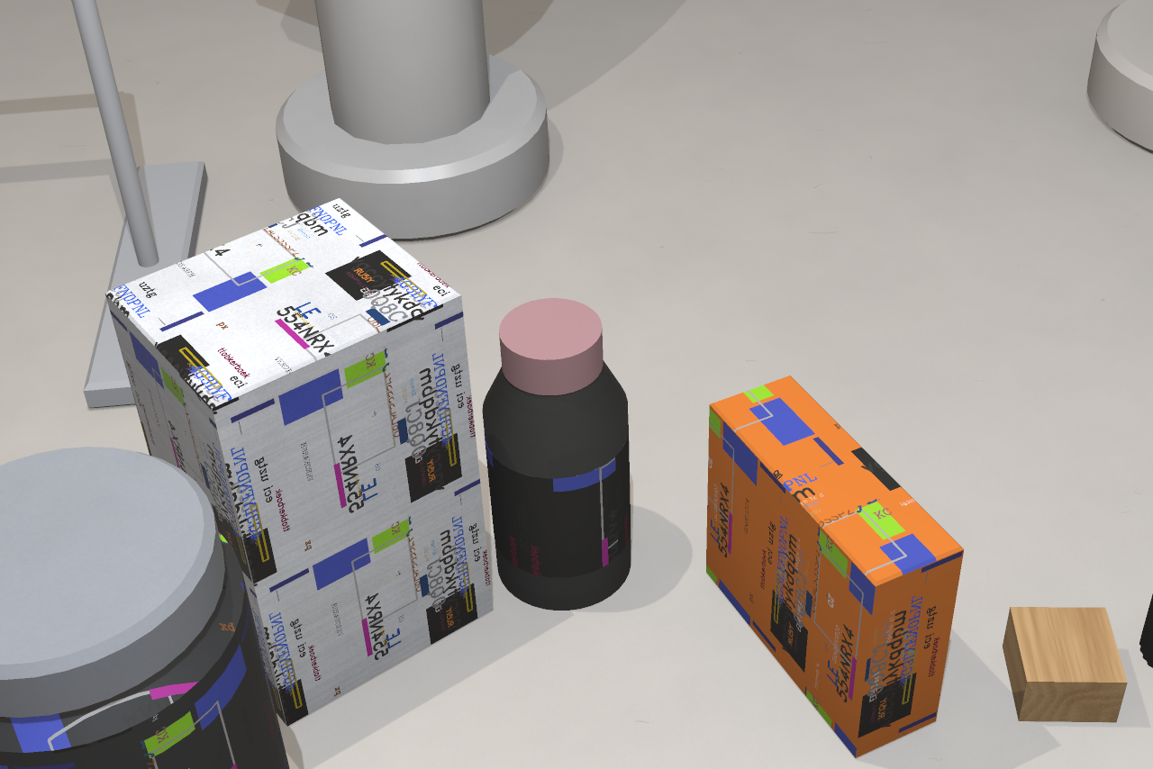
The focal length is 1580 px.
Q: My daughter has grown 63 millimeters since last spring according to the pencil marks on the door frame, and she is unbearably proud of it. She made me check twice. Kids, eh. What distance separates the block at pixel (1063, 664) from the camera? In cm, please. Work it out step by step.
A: Actual size ≈ 3.2 cm
Opposite edges: (1006, 664), (1121, 664)
Apparent size = 1121 − 1006 = 115 px
Distance = focal length × actual size ÷ apparent size = 1580 × 3.2 ÷ 115 = 44.0 cm
